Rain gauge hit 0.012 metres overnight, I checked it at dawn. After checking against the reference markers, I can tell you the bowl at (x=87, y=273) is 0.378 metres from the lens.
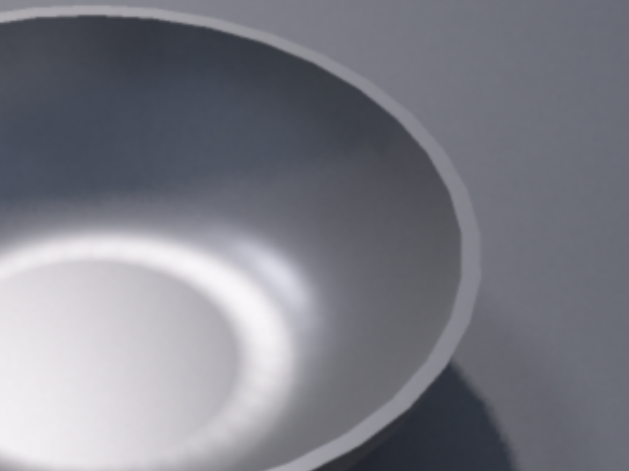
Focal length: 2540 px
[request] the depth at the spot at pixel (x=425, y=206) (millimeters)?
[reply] ~365 millimeters
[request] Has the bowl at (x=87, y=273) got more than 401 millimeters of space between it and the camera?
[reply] No
